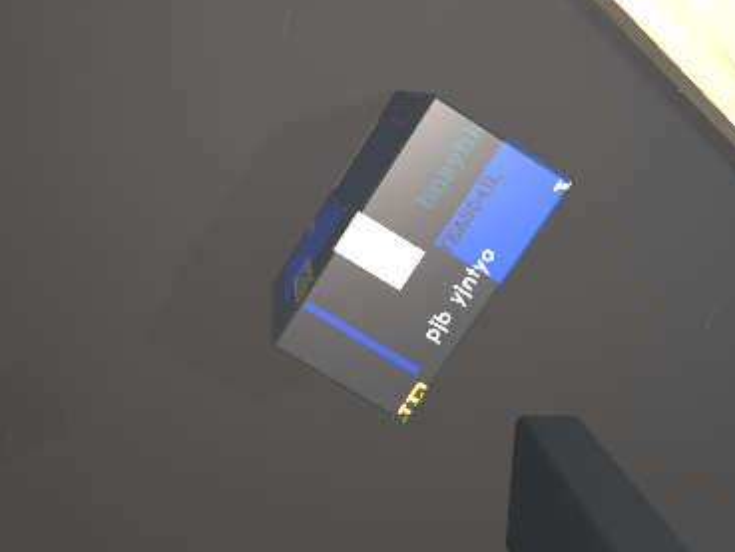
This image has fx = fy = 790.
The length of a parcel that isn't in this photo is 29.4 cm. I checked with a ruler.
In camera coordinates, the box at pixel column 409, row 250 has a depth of 20.7 cm.
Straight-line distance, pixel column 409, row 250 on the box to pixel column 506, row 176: 3.1 cm.
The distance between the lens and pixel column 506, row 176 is 20.5 cm.
